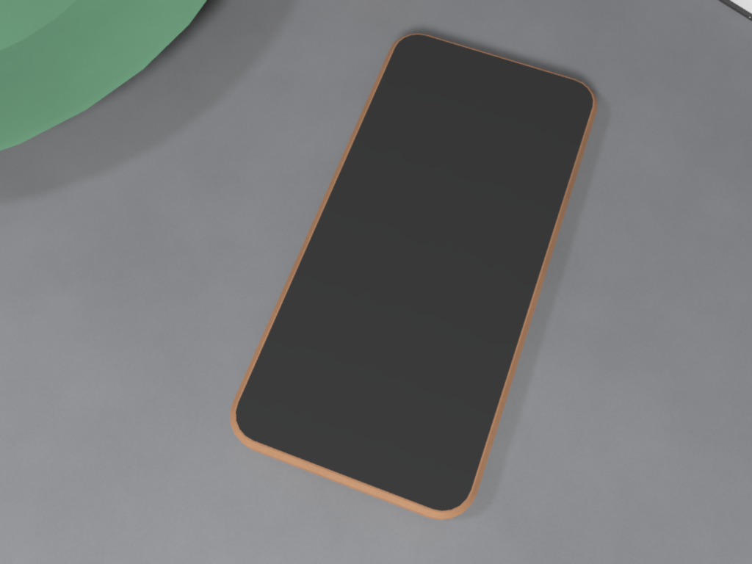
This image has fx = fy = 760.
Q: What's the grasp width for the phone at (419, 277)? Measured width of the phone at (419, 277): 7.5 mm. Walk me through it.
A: 7.5 mm can't be right, so I'll go by the picture.
Depth ≈ 23.9 cm
Endpoints: (306, 237), (534, 308)
Size in the image = √((534 − 306)² + (308 − 237)²) = 239 px
True size = depth × size in the image ÷ focal length = 23.9 × 239 ÷ 760 = 7.5 cm
